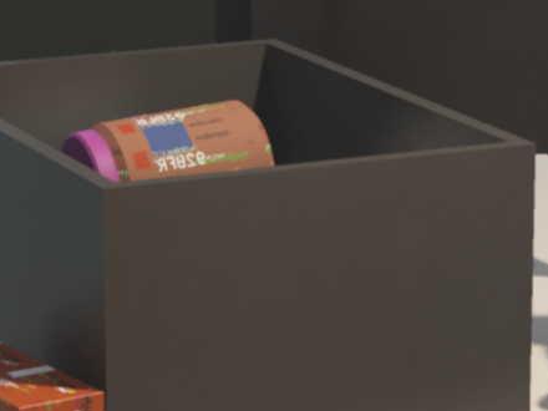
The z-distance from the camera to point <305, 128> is 230 centimeters.
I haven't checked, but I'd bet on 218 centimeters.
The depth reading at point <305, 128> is 230 centimeters.
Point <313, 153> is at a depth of 230 centimeters.
